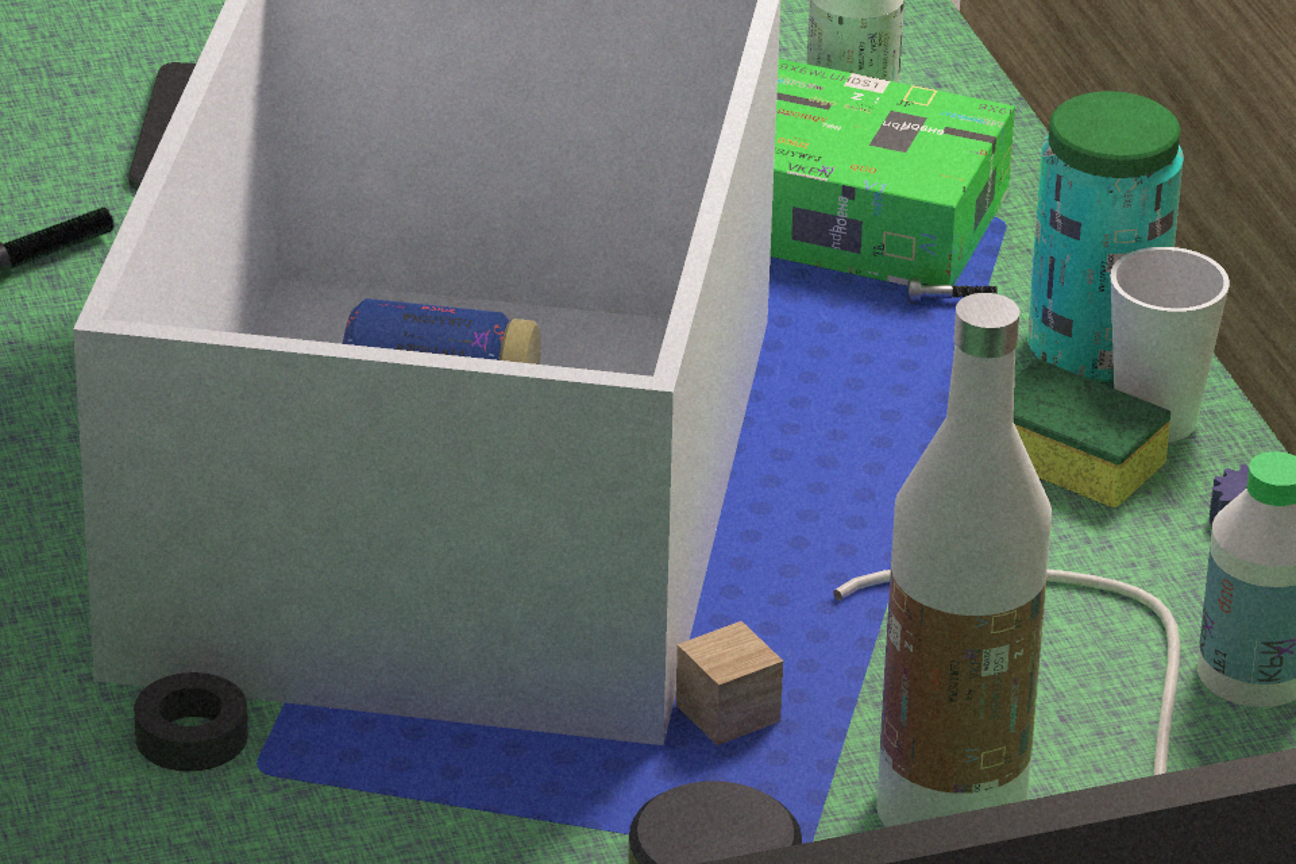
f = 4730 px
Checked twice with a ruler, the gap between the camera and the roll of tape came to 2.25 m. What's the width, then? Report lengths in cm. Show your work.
Depth ≈ 225.0 cm (from the question)
Opposite edges: (136, 725), (246, 718)
Apparent size = √((246 - 136)² + (725 - 718)²) = 110 px
Actual size = depth · apparent size / focal length = 225.0 · 110 / 4730 = 5.2 cm
